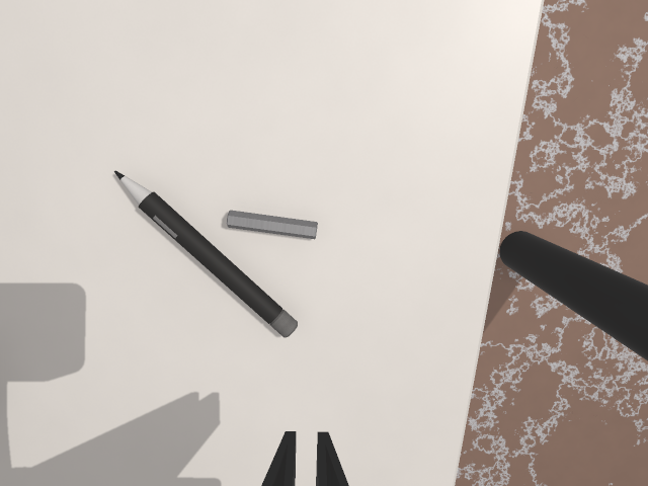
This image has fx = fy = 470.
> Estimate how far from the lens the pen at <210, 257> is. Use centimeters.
22.2 cm
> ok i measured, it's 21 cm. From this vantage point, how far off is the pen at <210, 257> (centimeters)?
21 cm
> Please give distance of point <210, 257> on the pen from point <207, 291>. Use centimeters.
2.2 cm
